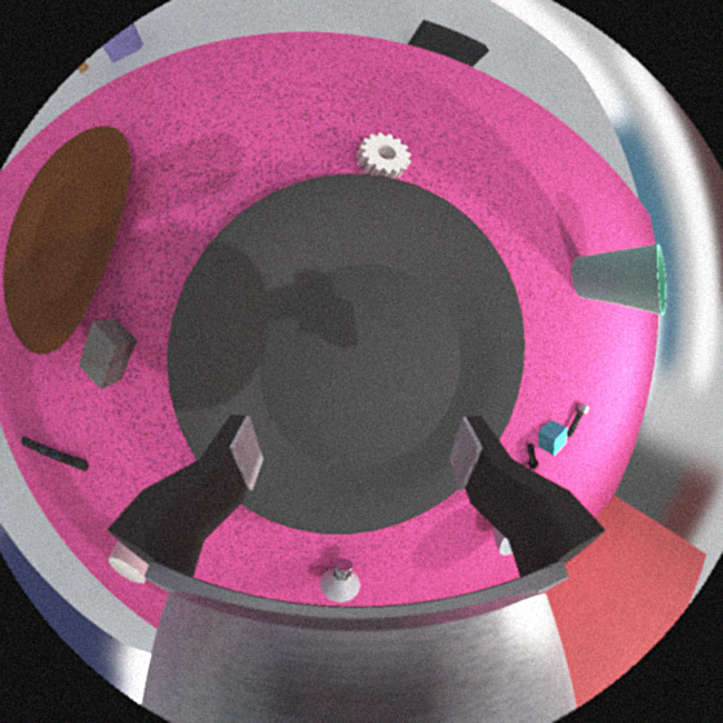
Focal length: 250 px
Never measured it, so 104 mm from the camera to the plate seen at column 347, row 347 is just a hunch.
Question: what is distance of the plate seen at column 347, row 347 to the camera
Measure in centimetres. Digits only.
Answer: 15.2

